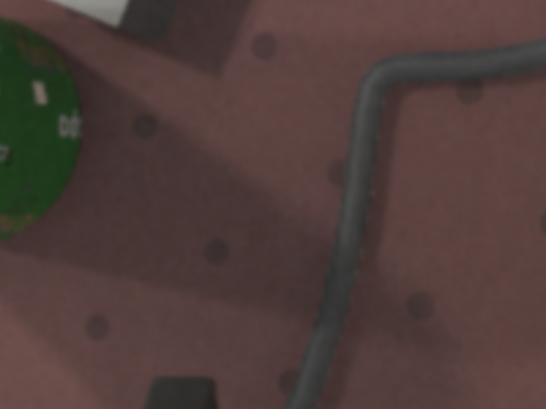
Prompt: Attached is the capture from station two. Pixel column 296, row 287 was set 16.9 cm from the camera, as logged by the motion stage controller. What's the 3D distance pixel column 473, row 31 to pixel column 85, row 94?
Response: approx. 6.4 cm

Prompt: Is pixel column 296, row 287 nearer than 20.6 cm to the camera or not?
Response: yes

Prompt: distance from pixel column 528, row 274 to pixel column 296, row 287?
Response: approx. 3.6 cm

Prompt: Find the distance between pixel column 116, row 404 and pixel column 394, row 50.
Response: approx. 7.2 cm

